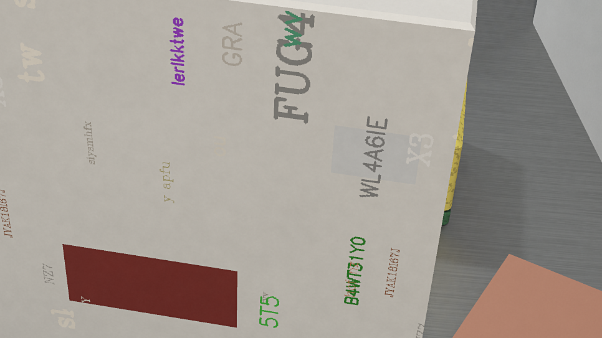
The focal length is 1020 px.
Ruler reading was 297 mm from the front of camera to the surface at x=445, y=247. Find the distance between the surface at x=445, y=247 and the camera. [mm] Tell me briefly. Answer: According to the information above, 297 mm.
